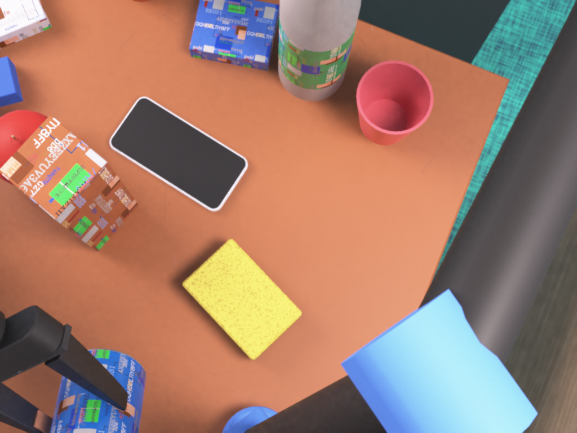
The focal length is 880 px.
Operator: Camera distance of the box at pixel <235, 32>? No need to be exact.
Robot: around 98 cm
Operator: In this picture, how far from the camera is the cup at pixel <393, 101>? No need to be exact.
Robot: around 99 cm
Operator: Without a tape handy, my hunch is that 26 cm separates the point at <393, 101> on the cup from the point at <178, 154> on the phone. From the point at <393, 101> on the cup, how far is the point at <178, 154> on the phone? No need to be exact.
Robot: around 25 cm
